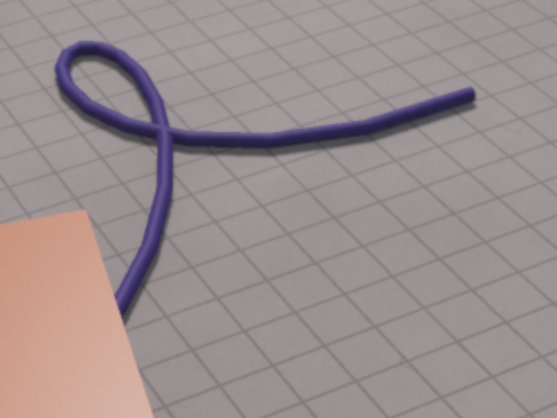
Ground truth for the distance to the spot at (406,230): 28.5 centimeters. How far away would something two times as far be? 57 centimeters
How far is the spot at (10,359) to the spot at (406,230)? 10.9 centimeters
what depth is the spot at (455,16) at 34.6 centimeters
